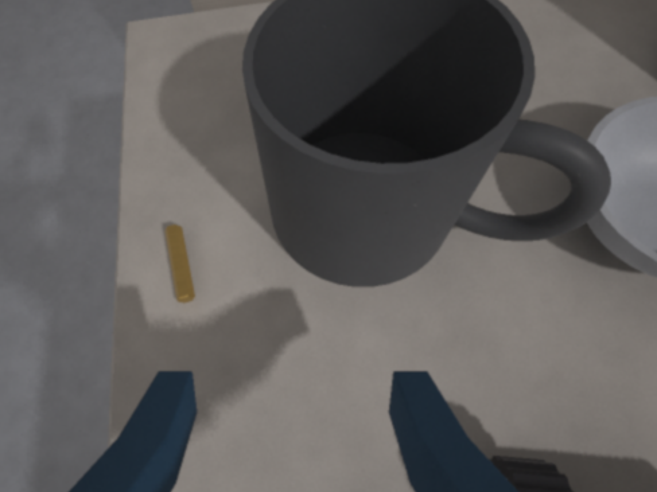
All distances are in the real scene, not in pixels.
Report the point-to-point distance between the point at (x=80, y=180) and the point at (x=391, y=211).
Estimated: 1291 mm.
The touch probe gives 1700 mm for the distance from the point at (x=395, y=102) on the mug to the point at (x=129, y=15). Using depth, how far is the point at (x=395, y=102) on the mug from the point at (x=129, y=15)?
I get 1700 mm.
